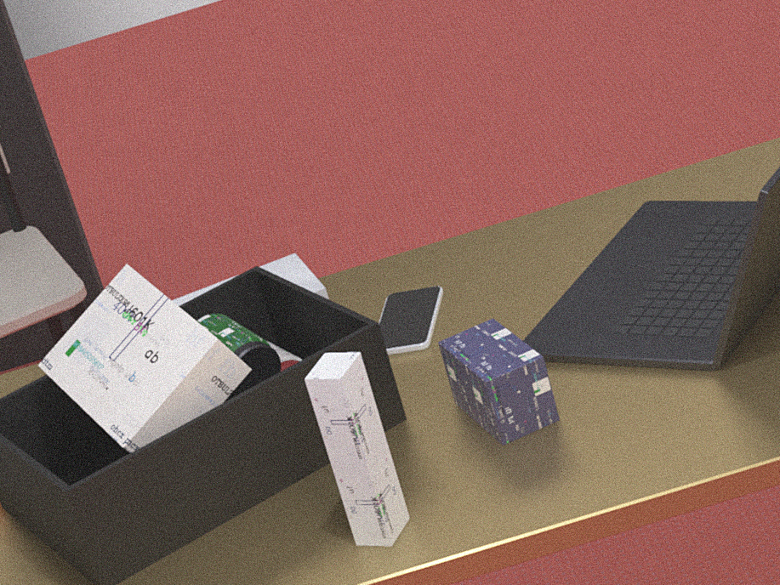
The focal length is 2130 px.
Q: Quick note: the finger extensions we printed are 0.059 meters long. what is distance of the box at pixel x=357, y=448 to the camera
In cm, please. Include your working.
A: Real size ≈ 20.0 cm
Edges: (328, 353), (386, 546)
Apparent size = √((386 - 328)² + (546 - 353)²) = 202 px
Distance from the camera = focal length × real size / apparent size = 2130 × 20.0 / 202 = 210.9 cm
